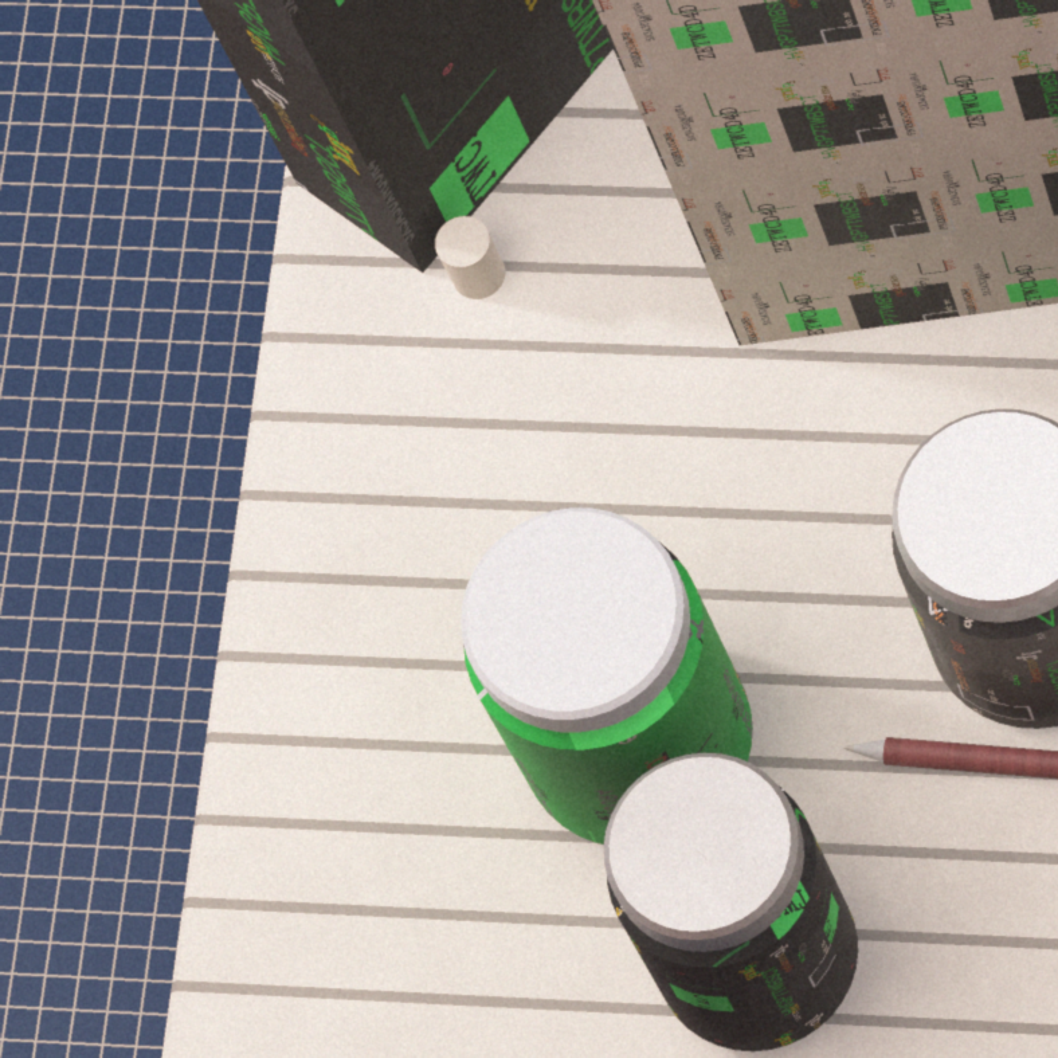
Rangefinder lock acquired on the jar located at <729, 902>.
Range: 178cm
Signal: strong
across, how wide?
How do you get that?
Distance from the camera: about 178.0 cm (given)
Endpoints: (636, 948), (822, 855)
Apparent span = sqrt((822 - 636)^2 + (948 - 855)^2) = 208 px
Focal length: about 7200 px
Real span = distance from the camera * apparent span / focal length = 178.0 * 208 / 7200 = 5.1 cm
